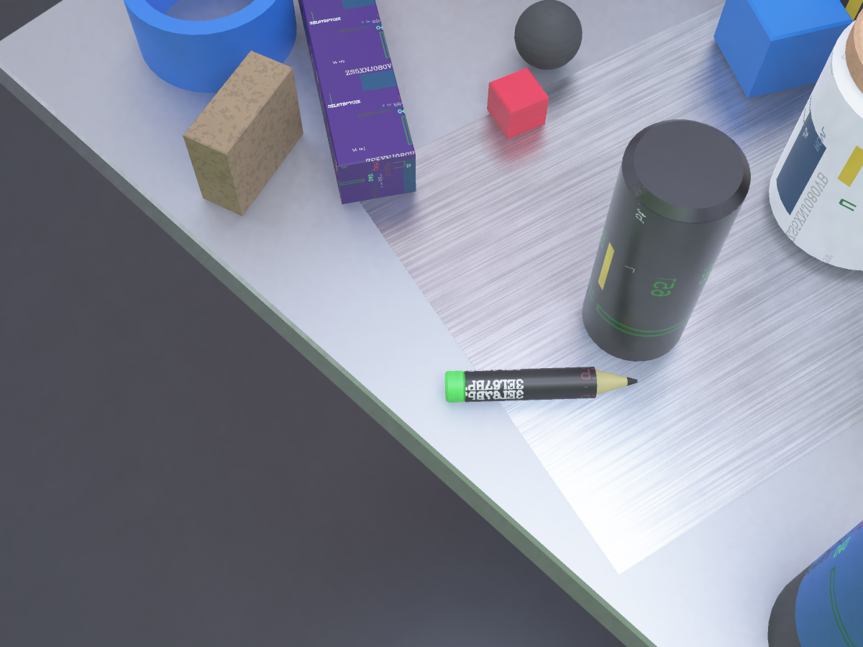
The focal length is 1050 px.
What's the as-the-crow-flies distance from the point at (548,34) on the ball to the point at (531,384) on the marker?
As the crow flies, the point at (548,34) on the ball to the point at (531,384) on the marker is 21cm.
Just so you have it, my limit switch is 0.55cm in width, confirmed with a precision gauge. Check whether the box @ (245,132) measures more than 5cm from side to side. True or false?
true
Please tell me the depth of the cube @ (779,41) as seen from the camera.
The cube @ (779,41) has a depth from the camera of 58cm.
